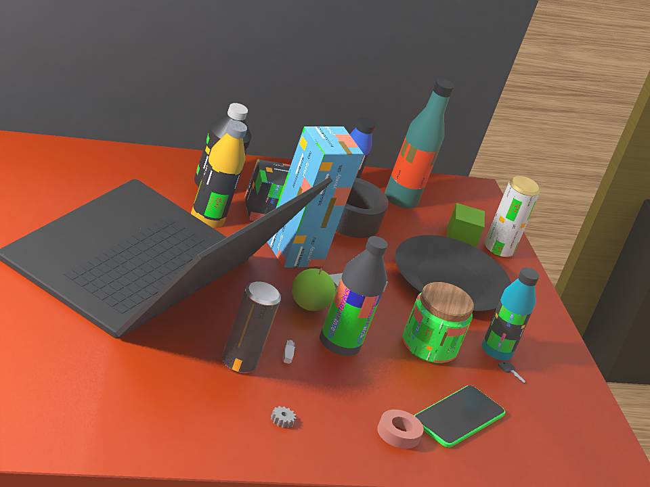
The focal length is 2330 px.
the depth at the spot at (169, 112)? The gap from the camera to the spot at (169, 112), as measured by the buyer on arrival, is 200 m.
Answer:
Roughly 3.92 m. The 200 m figure must have the wrong number or unit.
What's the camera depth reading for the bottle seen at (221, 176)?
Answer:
It's 3.61 m away.
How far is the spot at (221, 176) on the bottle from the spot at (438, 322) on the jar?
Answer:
They're about 0.41 m apart.
